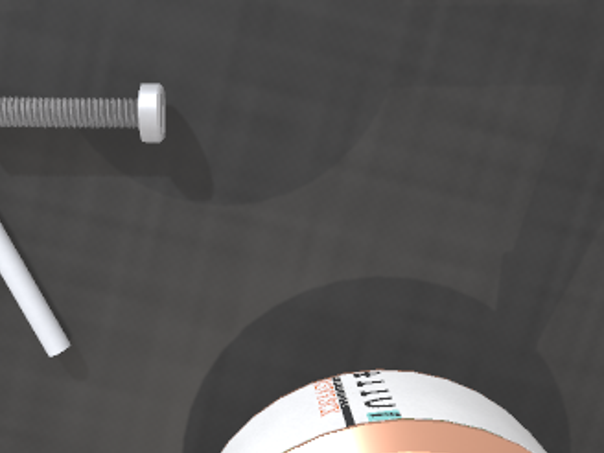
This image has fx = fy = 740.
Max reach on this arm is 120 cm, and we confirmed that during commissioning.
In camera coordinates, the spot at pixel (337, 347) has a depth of 16.3 cm.
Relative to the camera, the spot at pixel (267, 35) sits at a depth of 15.2 cm.
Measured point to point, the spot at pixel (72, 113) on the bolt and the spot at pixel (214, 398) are 6.8 cm apart.
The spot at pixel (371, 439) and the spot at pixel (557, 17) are 9.2 cm apart.
